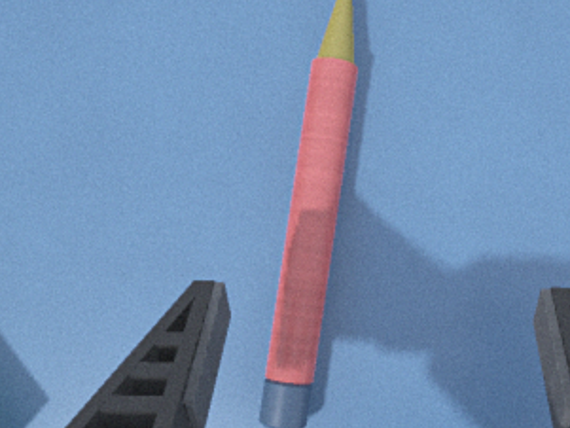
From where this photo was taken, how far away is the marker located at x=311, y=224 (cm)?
The camera is 17.1 cm from the marker located at x=311, y=224.
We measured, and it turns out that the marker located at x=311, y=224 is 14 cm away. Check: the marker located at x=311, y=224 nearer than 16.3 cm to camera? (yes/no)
yes
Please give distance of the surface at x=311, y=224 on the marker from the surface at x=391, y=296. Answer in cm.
I get 2.4 cm.
